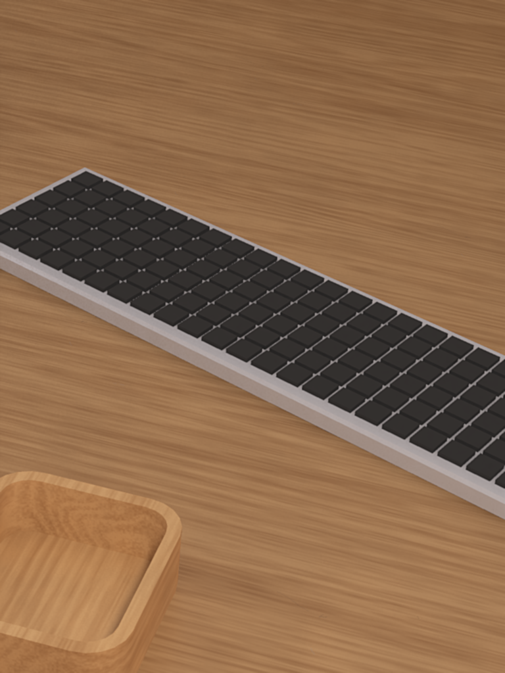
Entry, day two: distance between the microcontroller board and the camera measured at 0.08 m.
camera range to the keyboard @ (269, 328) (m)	1.1
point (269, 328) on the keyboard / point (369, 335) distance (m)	0.06
